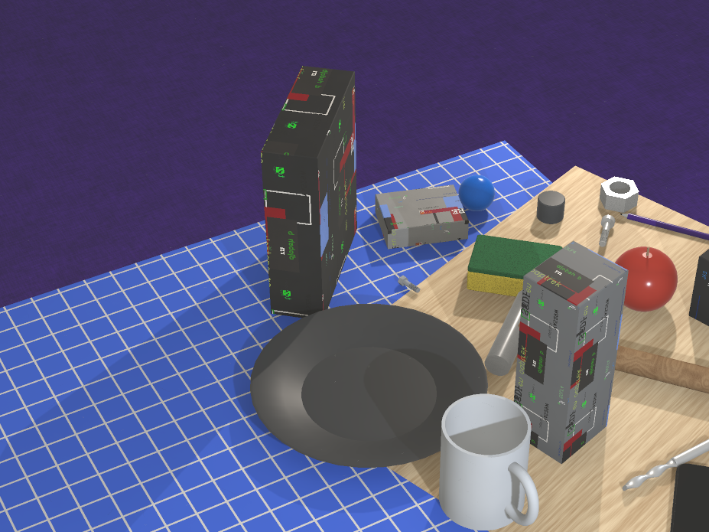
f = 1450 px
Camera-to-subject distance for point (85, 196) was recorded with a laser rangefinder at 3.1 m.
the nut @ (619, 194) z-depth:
1.68 m.
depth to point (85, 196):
3.1 m.
